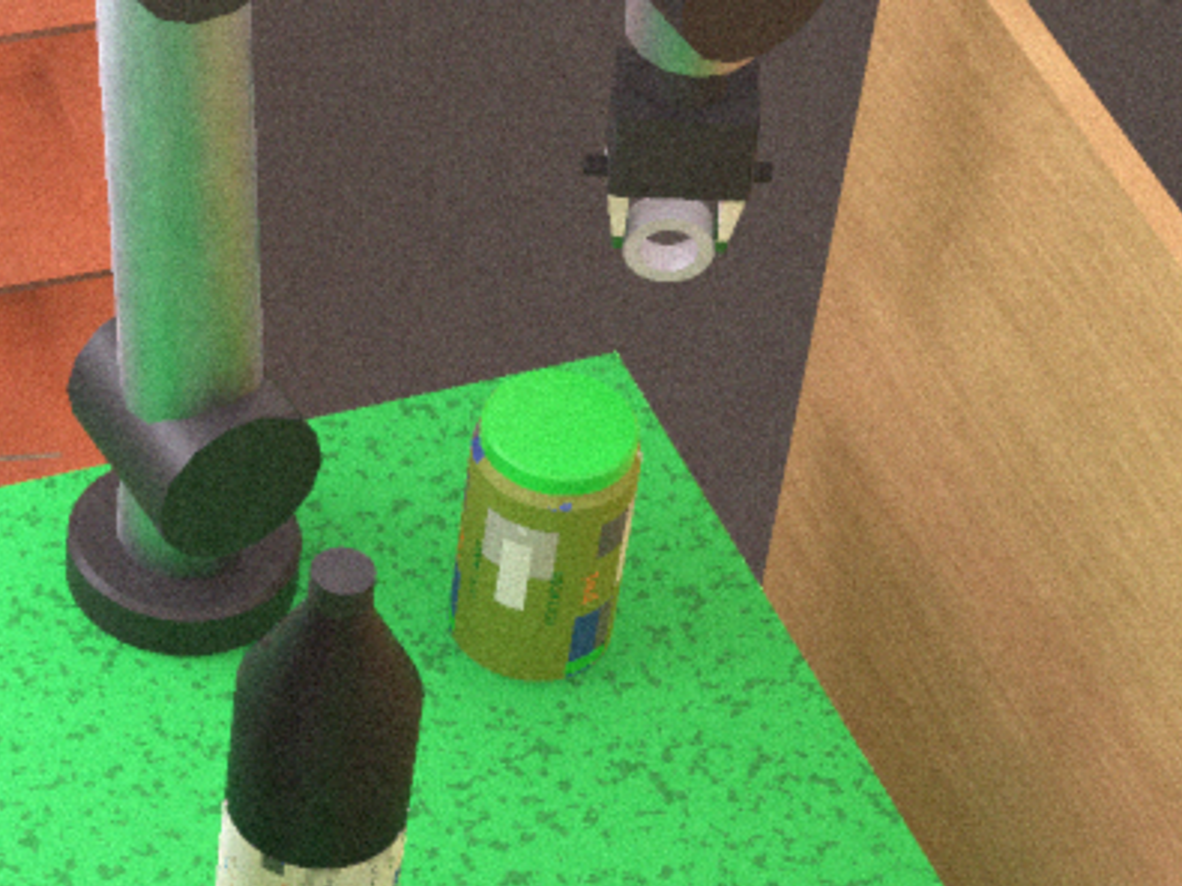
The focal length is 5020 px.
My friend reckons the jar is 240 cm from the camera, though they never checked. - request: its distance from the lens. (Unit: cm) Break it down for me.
True size ≈ 8.7 cm
Opposite edges: (461, 514), (627, 537)
Size in pixels = √((627 - 461)² + (537 - 514)²) = 168 px
Depth = focal length · true size / size in pixels = 5020 · 8.7 / 168 = 260.0 cm
